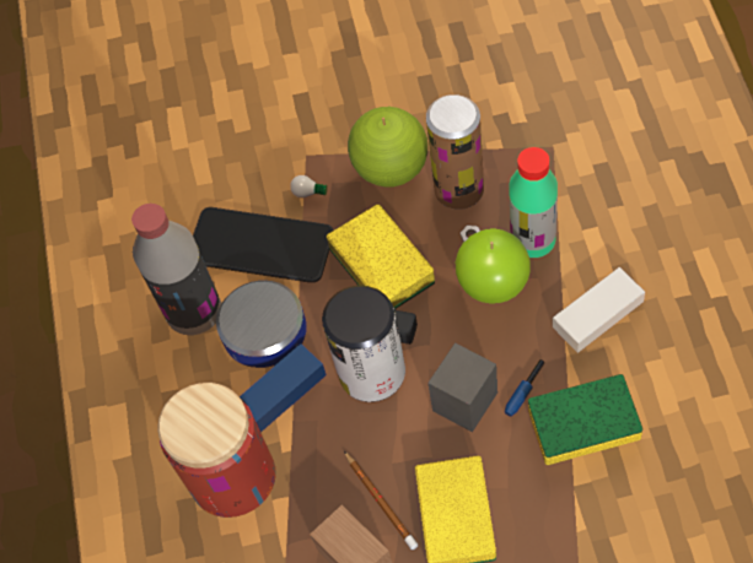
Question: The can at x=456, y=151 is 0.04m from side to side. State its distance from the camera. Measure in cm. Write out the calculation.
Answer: Actual size ≈ 4.0 cm (your figure)
Endpoints: (430, 154), (480, 150)
Size in pixels = √((480 - 430)² + (154 - 150)²) = 50 px
Focal length ≈ 1280 px
Depth = focal length × actual size / size in pixels = 1280 × 4.0 / 50 = 102.4 cm
